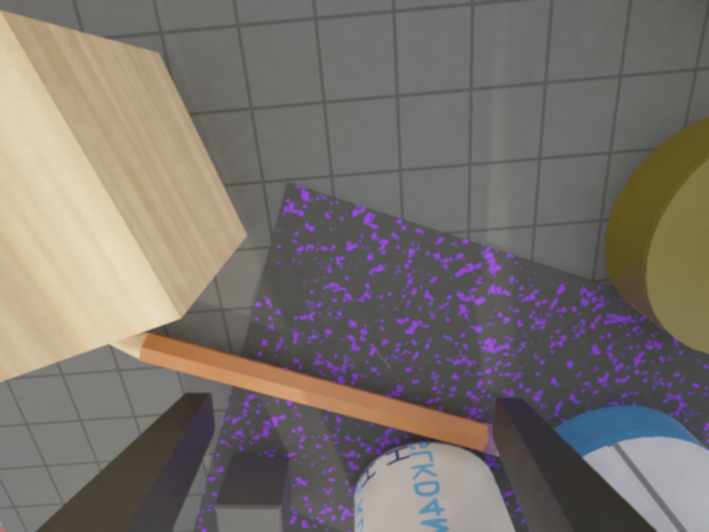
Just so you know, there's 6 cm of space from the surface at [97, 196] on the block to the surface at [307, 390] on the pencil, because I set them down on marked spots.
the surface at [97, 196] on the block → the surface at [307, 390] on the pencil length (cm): 6
